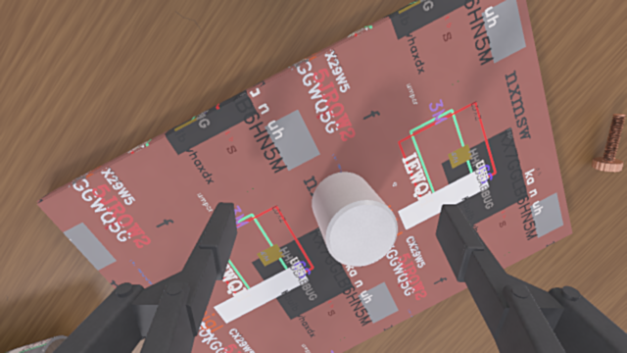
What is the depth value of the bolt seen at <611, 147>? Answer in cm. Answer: Around 21 cm
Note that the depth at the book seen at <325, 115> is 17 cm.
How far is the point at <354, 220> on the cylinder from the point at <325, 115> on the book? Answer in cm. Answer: Around 5 cm
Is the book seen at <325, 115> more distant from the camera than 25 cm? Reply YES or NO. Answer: NO
